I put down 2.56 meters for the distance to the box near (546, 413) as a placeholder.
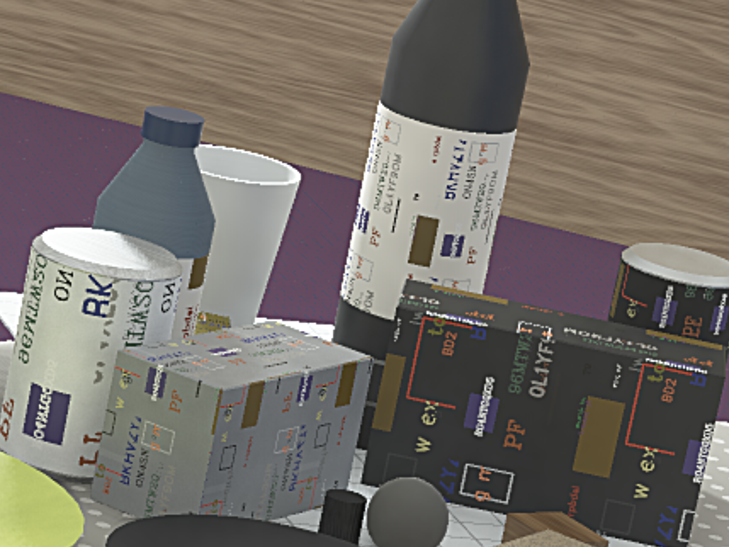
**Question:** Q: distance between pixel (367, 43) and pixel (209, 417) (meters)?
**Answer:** ~3.64 meters

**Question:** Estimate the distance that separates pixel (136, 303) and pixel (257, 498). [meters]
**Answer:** ~0.11 meters

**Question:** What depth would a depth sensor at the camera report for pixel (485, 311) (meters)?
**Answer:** ~2.27 meters

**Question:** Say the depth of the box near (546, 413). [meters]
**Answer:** ~2.25 meters

